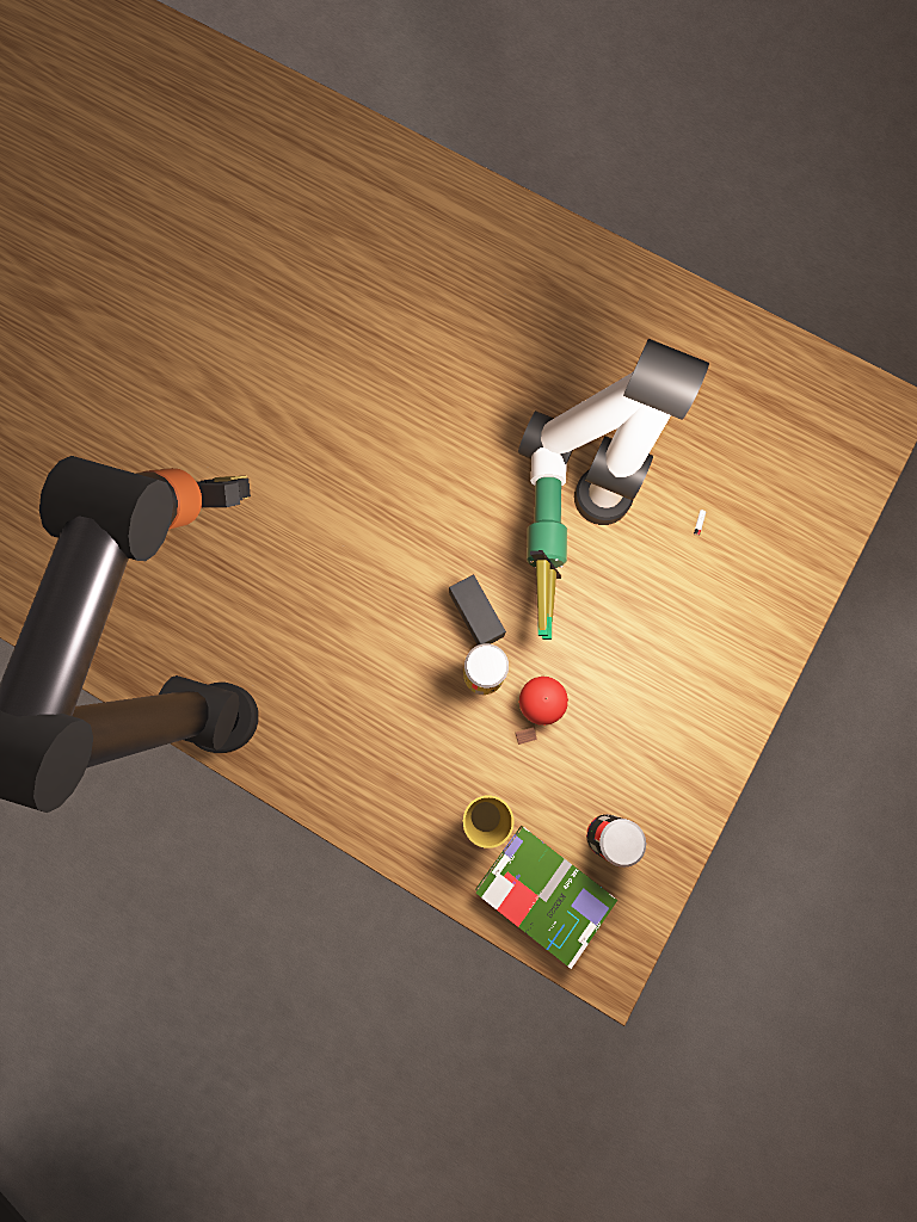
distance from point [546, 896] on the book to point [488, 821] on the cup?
14 cm.
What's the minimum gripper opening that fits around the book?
12 cm.
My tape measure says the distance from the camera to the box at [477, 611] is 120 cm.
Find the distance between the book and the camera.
113.4 cm.
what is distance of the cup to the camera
118.4 cm.
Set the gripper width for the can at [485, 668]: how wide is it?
6.3 cm.
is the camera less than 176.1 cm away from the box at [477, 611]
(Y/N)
Y.
